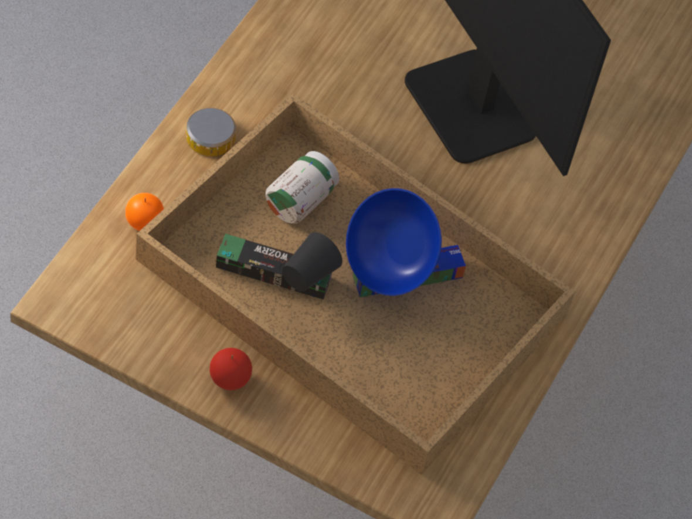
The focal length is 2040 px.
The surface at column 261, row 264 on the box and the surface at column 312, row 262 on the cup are 0.4 feet apart.
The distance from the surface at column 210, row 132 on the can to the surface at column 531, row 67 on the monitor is 1.8 feet.
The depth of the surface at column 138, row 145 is 14.4 feet.
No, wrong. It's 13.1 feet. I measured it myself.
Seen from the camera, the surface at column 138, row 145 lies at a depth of 13.1 feet.
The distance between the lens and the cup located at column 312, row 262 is 9.8 feet.
